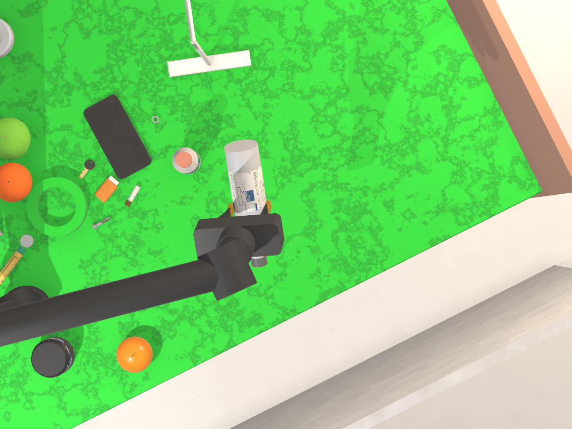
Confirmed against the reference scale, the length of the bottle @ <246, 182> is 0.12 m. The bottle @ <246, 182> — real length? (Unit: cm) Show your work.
Physical size: about 12.0 cm (given)
There's nothing to calculate: the length is 12.0 cm.
